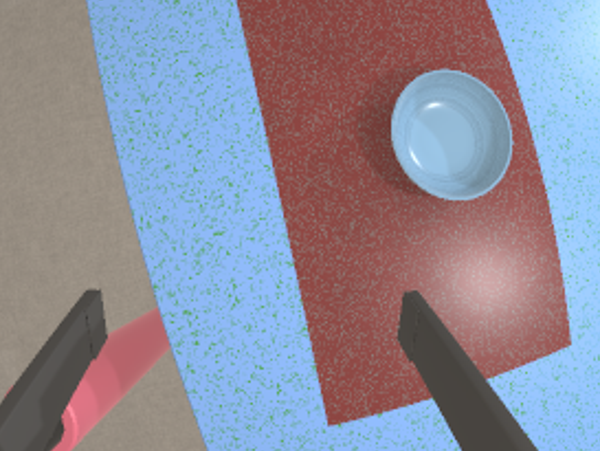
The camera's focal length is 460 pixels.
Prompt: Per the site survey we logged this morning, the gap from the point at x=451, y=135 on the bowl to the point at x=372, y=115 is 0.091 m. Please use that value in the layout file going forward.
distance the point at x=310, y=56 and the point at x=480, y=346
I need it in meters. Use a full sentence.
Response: The segment joining the point at x=310, y=56 and the point at x=480, y=346 has a length of 0.371 m.

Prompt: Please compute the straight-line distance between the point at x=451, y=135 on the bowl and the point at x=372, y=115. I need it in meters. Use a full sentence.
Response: In the real scene, the point at x=451, y=135 on the bowl and the point at x=372, y=115 are separated by 0.091 m, point to point.

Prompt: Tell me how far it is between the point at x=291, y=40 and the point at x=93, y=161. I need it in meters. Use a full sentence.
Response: Taking depth into account, the point at x=291, y=40 and the point at x=93, y=161 are 0.9 m apart.

